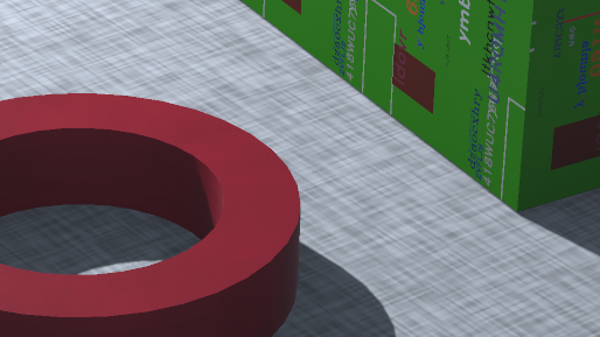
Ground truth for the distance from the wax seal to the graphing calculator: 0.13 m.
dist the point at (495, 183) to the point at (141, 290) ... 0.133 m.
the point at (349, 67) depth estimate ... 0.927 m.
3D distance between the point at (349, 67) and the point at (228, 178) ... 0.106 m.
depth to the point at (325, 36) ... 0.935 m.
